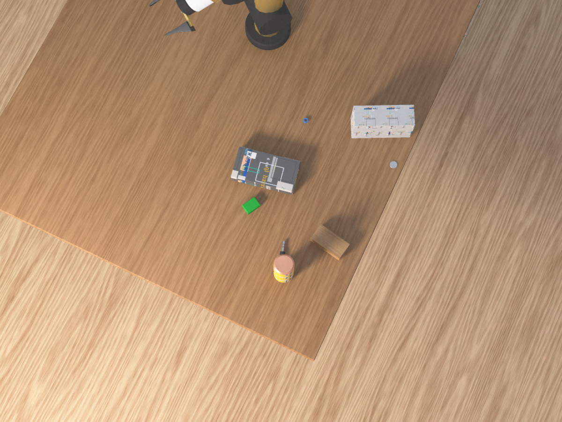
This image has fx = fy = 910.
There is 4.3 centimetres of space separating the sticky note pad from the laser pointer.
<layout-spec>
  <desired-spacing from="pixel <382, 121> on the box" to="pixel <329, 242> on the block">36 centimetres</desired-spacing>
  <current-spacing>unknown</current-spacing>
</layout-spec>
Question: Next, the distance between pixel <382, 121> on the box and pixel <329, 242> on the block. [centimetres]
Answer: 35

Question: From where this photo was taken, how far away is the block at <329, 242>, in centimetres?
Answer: 244

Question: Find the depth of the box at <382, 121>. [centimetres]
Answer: 244

